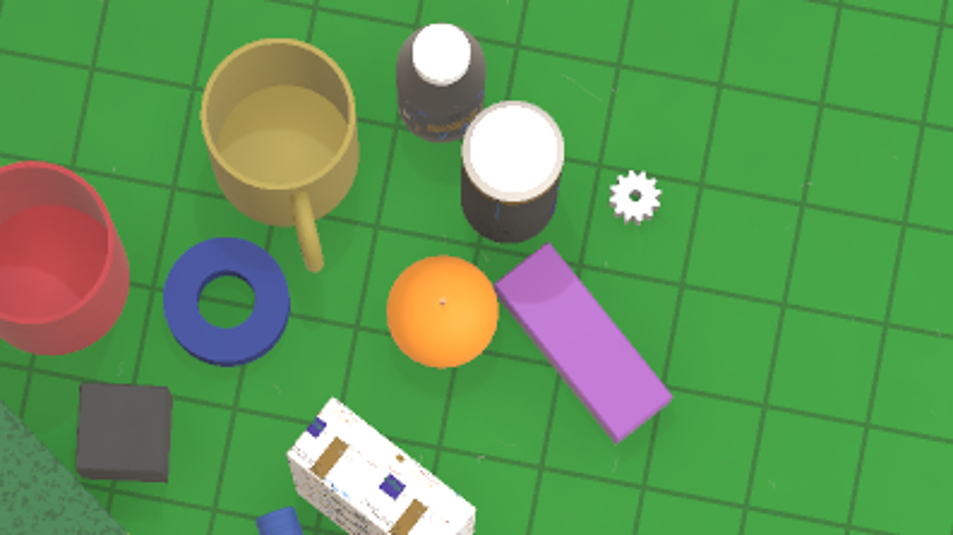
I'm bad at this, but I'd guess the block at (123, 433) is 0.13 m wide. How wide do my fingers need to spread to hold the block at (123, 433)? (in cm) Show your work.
Depth ≈ 216.6 cm
Opposite edges: (77, 430), (168, 434)
Size in the image = sqrt((168 - 77)^2 + (434 - 430)^2) = 91 px
Focal length ≈ 4050 px
Real size = depth * size in the image / focal length = 216.6 * 91 / 4050 = 4.9 cm
